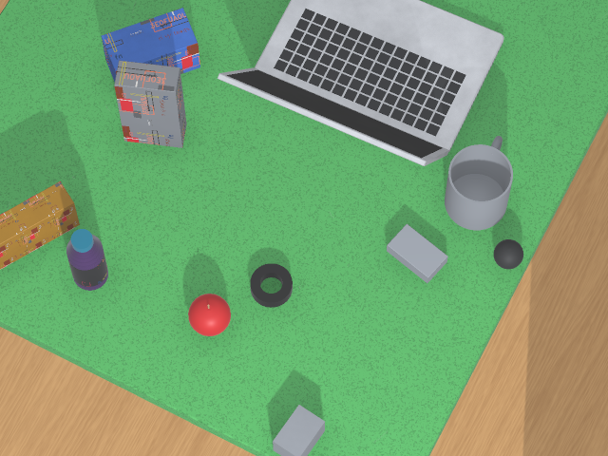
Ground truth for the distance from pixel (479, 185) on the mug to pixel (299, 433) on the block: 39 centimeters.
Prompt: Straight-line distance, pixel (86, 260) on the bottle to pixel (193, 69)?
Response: 32 centimeters

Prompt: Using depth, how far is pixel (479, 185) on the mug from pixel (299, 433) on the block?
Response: 39 centimeters

